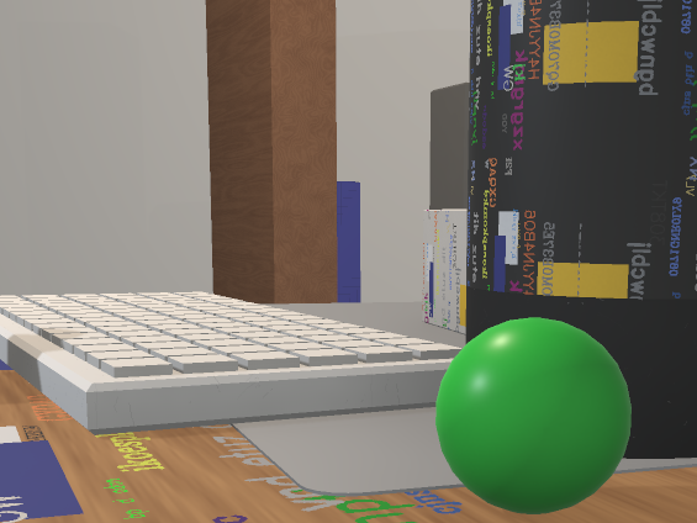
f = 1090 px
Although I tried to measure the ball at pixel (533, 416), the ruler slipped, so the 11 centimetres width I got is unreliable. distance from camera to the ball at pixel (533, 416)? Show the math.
True size ≈ 3.8 cm
Opposite edges: (464, 346), (602, 484)
Size in the image = √((602 − 464)² + (484 − 346)²) = 195 px
Depth = focal length × true size ÷ size in the image = 1090 × 3.8 ÷ 195 = 21.2 cm
